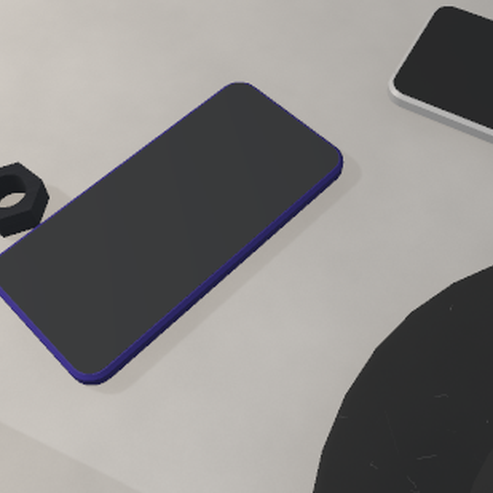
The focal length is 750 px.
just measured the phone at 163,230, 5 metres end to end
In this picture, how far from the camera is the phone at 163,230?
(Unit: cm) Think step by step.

5 metres can't be right, so I'll go by the picture.
Real span ≈ 14.2 cm
Edge pixels: (34, 334), (286, 112)
Span in the image = √((286 - 34)² + (334 - 112)²) = 336 px
Depth = focal length × real span / span in the image = 750 × 14.2 / 336 = 31.7 cm
